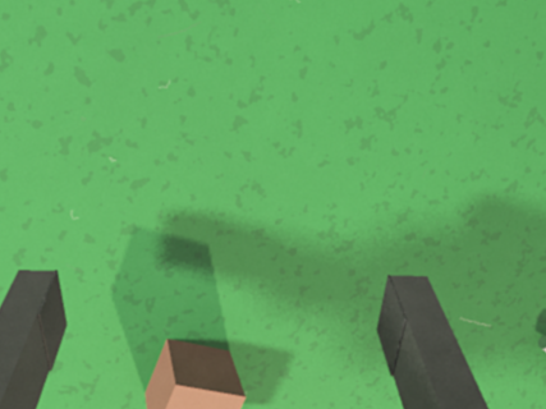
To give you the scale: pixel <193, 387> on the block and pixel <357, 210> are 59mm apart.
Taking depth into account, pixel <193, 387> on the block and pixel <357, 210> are 59mm apart.
